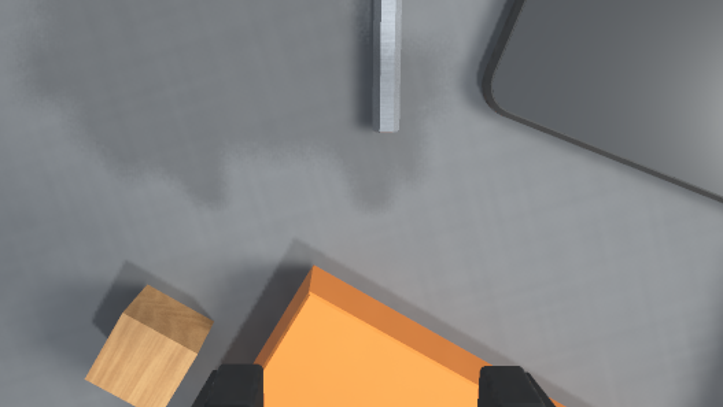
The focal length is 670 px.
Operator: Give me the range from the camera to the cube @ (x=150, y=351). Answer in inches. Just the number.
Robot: 7.9
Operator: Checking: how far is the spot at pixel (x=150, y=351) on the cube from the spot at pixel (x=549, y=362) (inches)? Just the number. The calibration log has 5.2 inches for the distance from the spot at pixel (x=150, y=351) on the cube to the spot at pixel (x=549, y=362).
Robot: 5.2
